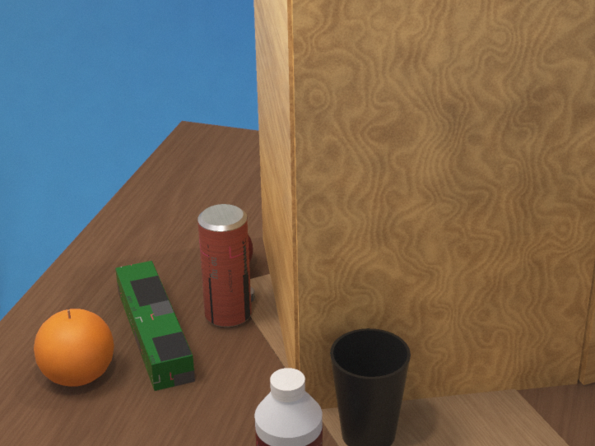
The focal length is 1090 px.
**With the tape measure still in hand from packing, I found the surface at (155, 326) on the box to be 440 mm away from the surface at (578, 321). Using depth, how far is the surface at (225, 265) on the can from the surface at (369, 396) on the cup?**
251 mm

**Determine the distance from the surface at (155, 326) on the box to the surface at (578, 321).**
It comes to 440 mm.

